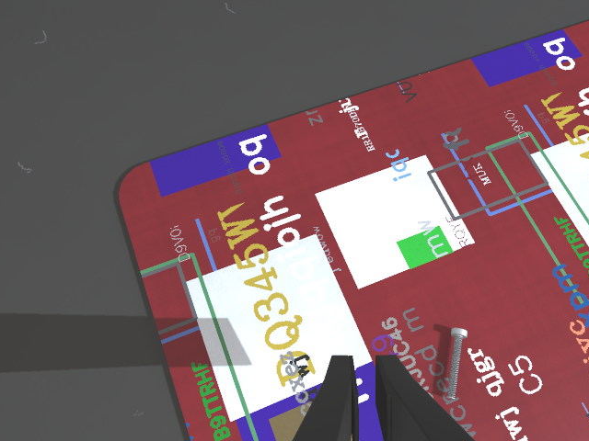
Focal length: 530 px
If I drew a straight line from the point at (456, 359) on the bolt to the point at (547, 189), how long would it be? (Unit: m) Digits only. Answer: 0.084
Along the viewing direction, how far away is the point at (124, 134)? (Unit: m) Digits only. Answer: 0.228
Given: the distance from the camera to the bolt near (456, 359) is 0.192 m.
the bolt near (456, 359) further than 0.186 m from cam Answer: Yes.
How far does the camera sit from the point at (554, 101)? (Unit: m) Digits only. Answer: 0.243
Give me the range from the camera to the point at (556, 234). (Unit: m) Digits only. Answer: 0.216
